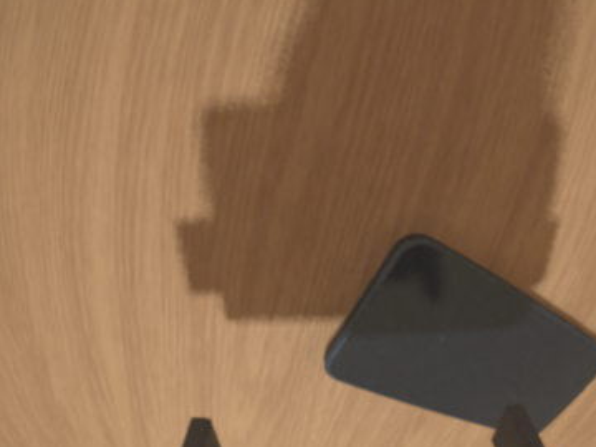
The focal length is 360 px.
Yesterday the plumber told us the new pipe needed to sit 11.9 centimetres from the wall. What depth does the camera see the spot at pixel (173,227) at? Approximately 13 centimetres.
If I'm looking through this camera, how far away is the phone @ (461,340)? Approximately 13 centimetres.
